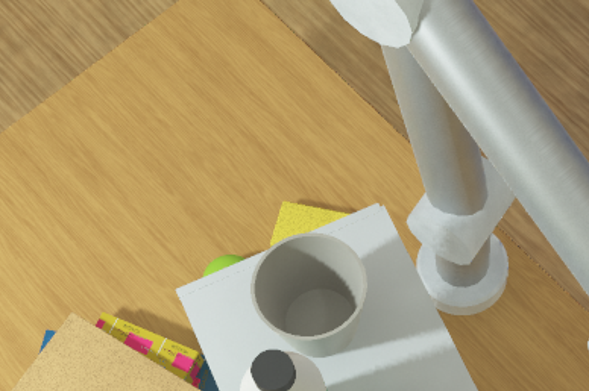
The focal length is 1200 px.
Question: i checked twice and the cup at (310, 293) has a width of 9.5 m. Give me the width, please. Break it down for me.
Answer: 9.5 m can't be right, so I'll go by the picture.
Depth ≈ 95.1 cm
Edge pixels: (270, 248), (355, 332)
Span in pixels = √((355 − 270)² + (332 − 248)²) = 120 px
Actual span = depth × span in pixels / focal length = 95.1 × 120 / 1200 = 9.5 cm
